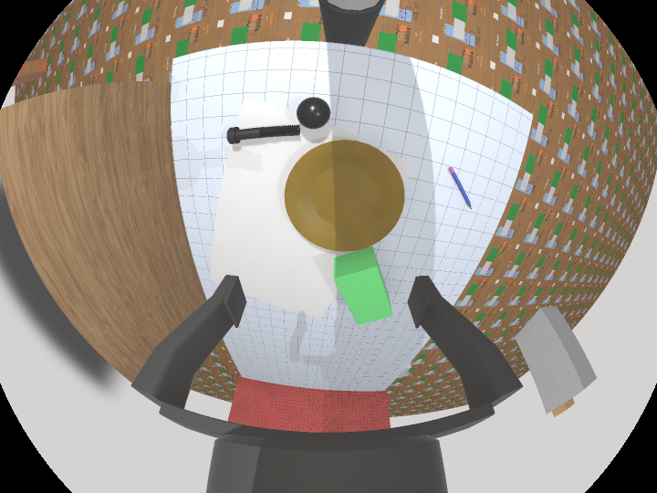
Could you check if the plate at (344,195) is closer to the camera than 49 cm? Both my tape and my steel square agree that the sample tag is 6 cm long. yes
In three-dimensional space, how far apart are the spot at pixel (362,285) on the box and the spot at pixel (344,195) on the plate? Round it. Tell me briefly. Close to 14 cm.
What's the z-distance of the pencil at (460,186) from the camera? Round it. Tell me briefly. Maybe 30 cm.
